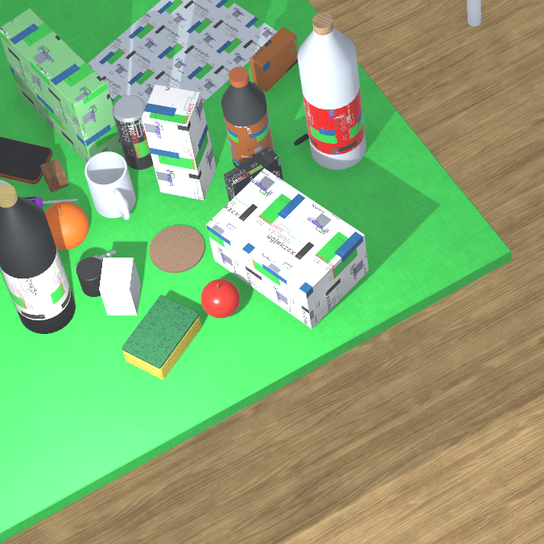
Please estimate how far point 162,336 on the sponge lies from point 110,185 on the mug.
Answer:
about 0.9 feet
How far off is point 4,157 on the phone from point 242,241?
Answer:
about 1.6 feet
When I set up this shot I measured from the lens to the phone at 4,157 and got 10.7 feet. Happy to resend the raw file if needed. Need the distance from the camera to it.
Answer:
10.7 feet
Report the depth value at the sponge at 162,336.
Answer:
about 9.9 feet
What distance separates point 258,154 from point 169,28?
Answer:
about 1.2 feet
